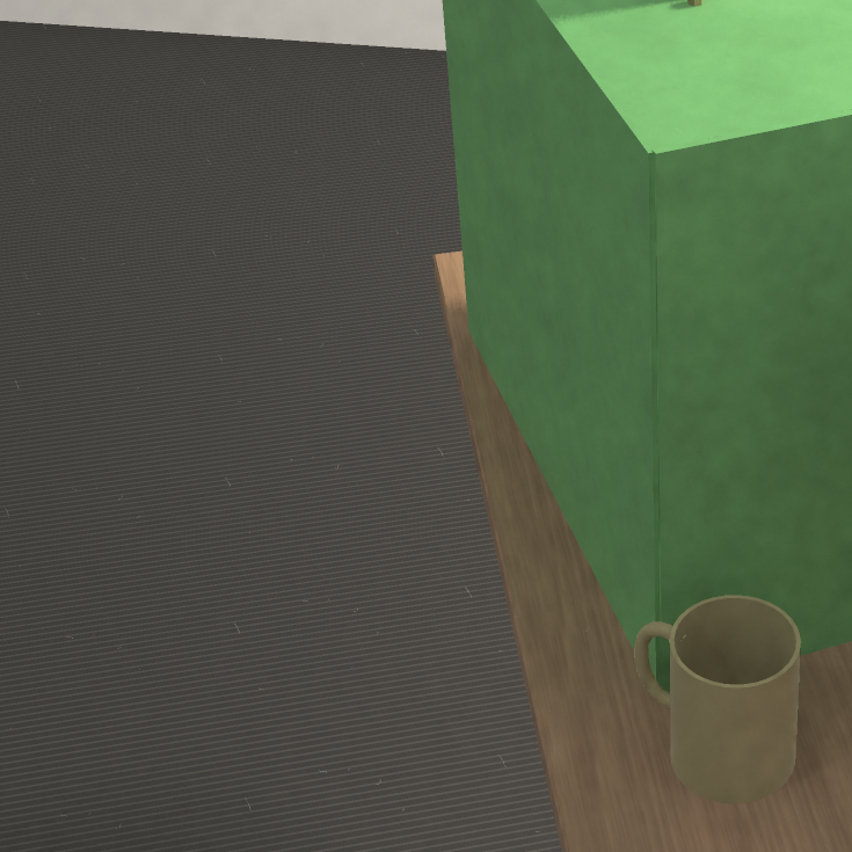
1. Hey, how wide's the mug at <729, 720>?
0.1 meters
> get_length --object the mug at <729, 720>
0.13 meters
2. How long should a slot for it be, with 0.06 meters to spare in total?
0.19 meters
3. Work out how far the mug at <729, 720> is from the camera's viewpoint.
1.24 meters
